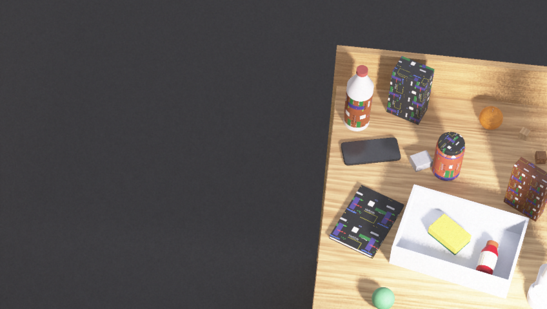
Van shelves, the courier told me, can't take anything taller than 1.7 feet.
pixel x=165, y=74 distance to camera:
16.9 feet
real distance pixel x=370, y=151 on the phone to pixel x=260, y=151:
3.9 feet
